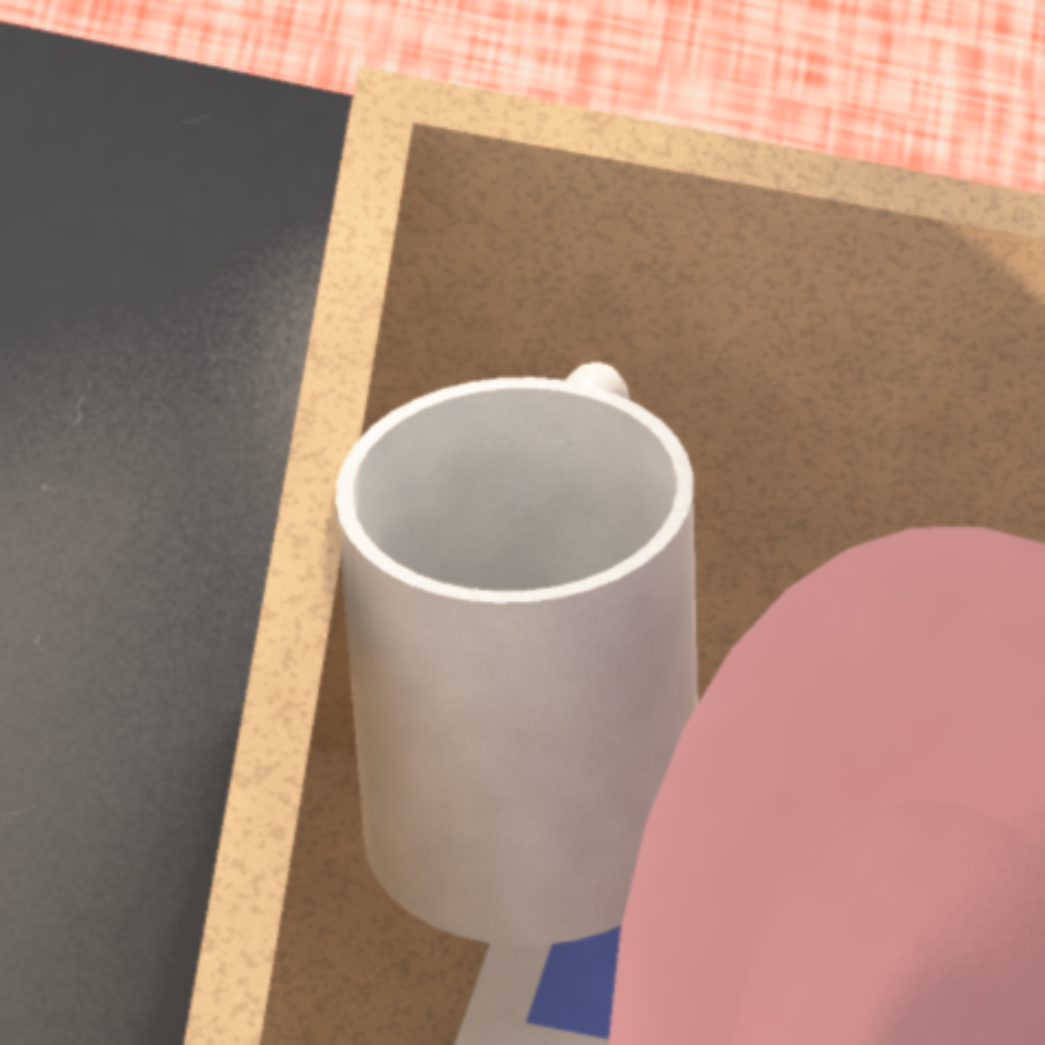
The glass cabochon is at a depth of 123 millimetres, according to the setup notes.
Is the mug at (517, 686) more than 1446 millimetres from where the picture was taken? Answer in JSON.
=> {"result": false}
